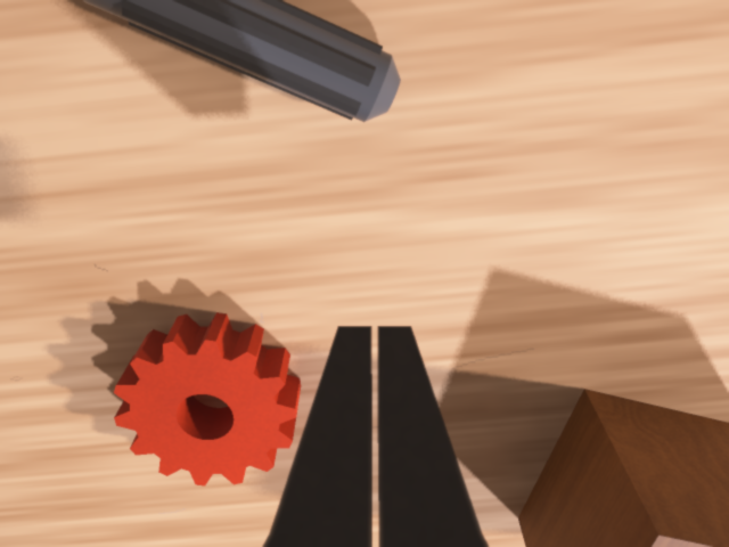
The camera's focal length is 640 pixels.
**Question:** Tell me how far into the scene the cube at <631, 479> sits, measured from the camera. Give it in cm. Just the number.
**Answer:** 12.1

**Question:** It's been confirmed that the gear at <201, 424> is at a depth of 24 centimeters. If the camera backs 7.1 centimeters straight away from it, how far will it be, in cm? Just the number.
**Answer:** 31.1

